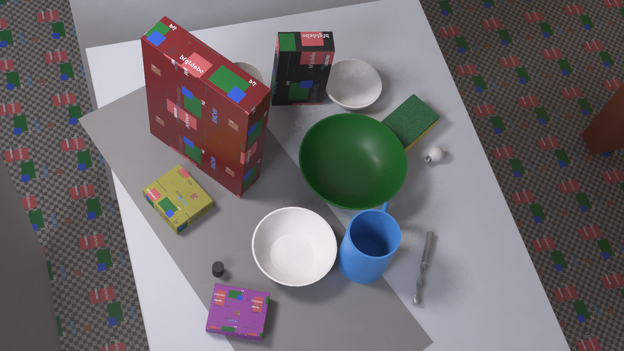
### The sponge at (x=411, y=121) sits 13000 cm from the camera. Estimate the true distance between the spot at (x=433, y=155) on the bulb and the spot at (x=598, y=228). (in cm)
roughly 121.2 cm

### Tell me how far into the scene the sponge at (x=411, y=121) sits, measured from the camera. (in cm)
I think there's been a mix-up: it looks like 141.9 cm, not 13000 cm.

